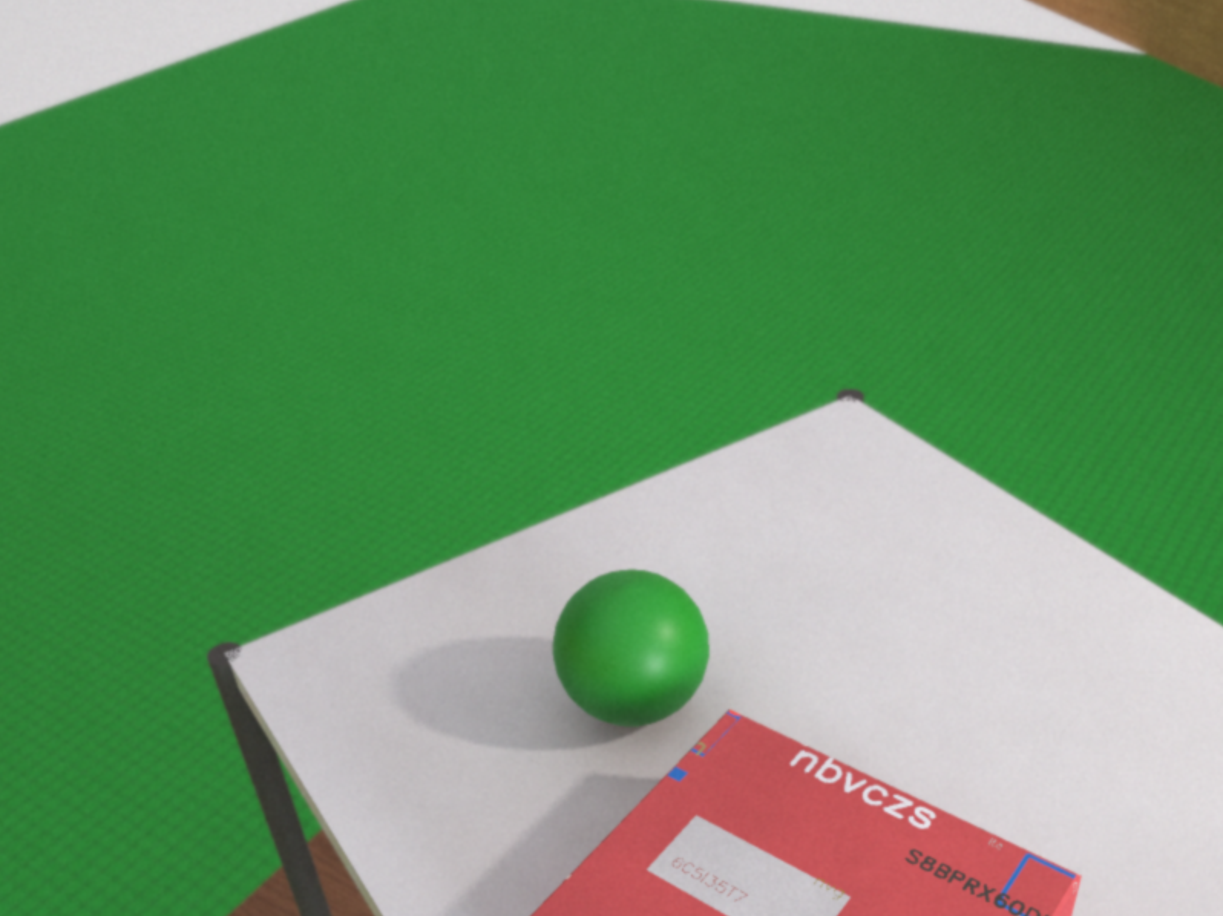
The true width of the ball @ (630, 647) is 3.8 cm.
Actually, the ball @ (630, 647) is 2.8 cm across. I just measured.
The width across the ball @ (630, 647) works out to 2.8 cm.
